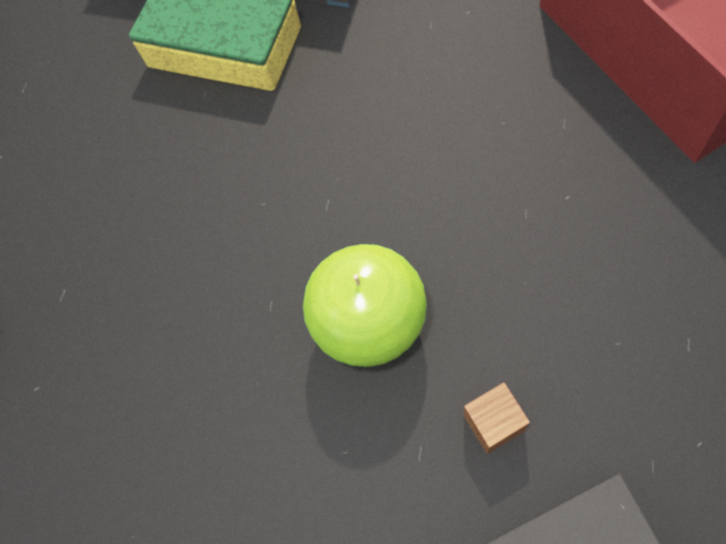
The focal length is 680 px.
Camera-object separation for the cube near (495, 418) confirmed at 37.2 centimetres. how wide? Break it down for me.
Distance ≈ 37.2 cm (your figure)
Edge pixels: (473, 431), (517, 405)
Apparent size = sqrt((517 - 473)^2 + (431 - 405)^2) = 51 px
Real size = distance * apparent size / focal length = 37.2 * 51 / 680 = 2.8 cm
